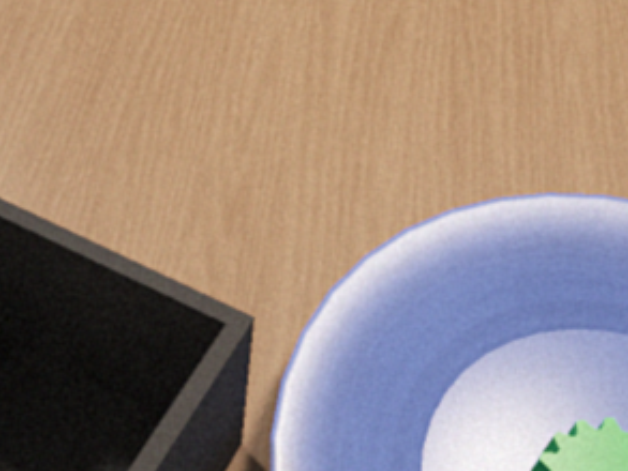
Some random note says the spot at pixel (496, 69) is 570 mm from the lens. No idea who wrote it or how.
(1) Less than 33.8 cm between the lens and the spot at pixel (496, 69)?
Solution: no
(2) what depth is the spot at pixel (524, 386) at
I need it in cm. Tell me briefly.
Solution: The camera sees the spot at pixel (524, 386) at a depth of 31.1 cm.
